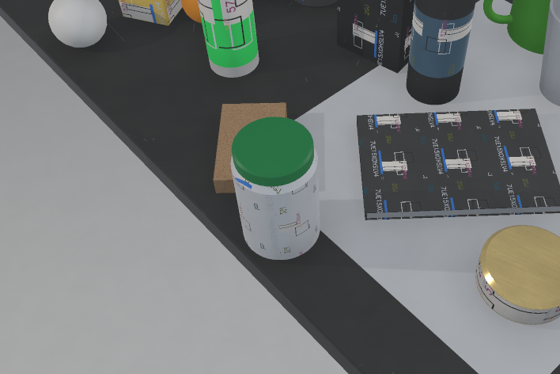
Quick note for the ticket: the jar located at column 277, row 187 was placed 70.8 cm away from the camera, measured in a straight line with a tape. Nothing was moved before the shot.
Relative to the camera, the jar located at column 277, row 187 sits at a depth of 70.8 cm.
